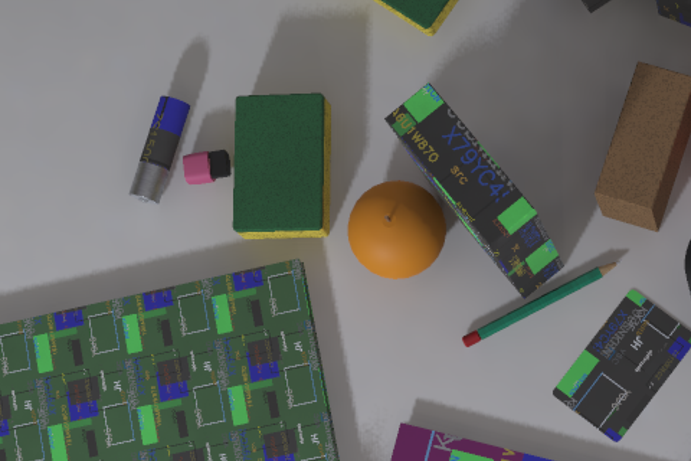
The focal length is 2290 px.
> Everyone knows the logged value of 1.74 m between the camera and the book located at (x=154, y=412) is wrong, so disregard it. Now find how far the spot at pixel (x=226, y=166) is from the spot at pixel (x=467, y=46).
Around 0.18 m.
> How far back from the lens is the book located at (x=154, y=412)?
Around 1.5 m.
